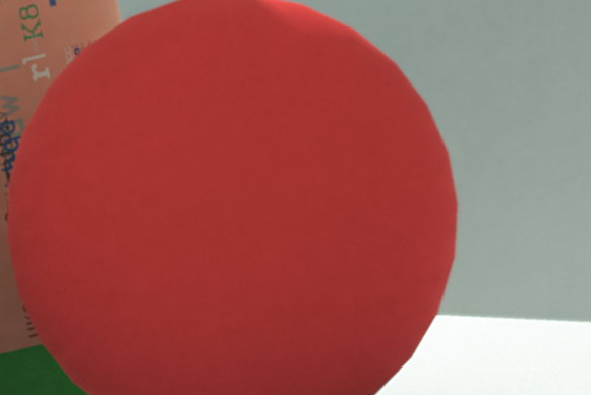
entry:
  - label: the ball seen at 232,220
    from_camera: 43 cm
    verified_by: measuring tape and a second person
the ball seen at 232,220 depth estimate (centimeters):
43
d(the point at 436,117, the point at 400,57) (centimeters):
9
